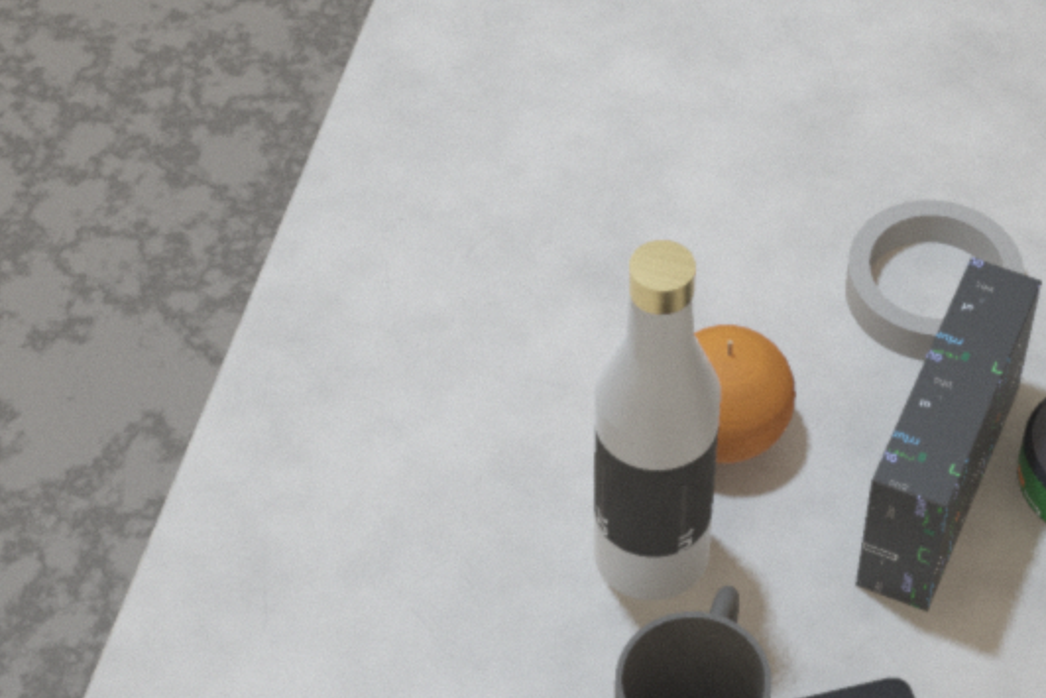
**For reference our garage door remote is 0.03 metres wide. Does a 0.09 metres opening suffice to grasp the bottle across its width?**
yes

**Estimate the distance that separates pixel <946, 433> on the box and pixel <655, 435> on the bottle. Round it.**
0.16 metres

